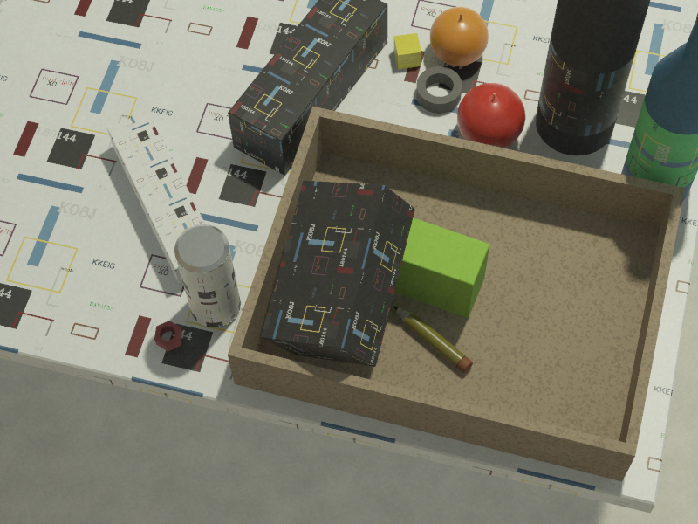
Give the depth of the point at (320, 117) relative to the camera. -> roughly 4.7 ft
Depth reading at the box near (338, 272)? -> roughly 4.2 ft
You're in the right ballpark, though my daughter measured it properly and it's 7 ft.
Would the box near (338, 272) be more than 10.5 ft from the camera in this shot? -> no
